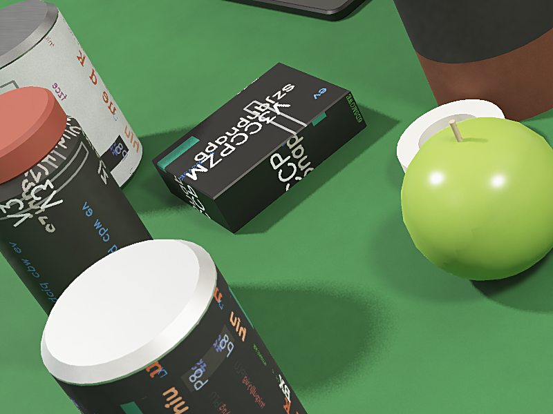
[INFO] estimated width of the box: 4.1 in.
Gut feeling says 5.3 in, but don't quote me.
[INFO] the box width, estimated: 4.1 in.
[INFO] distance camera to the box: 24.7 in.
